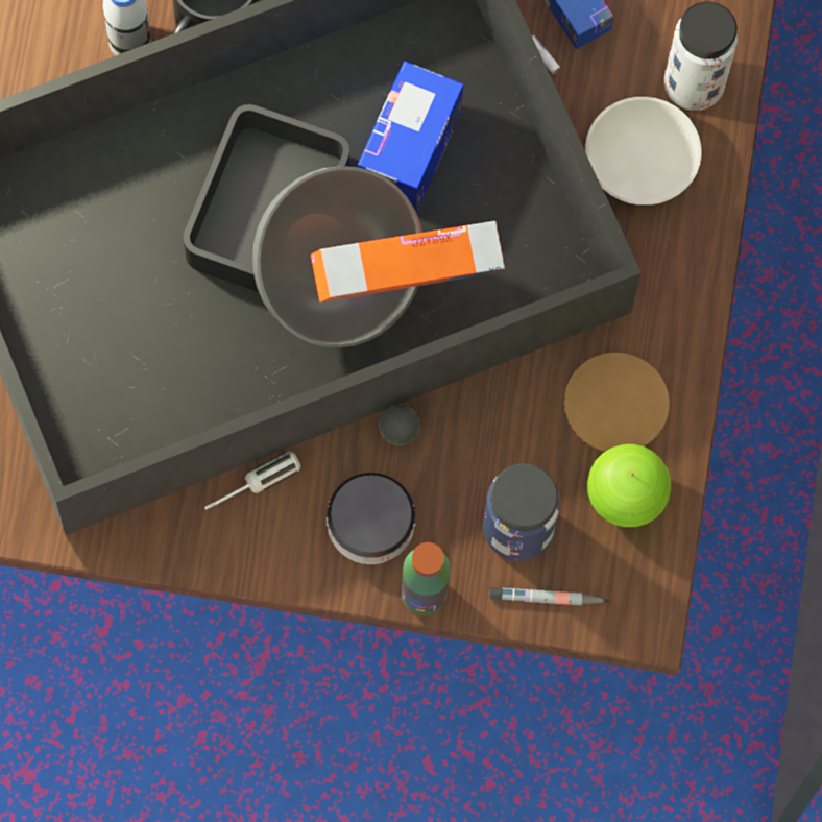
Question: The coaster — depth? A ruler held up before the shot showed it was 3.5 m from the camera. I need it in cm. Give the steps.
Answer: Depth = 350.0 cm (as stated)
Answer: 350.0 cm
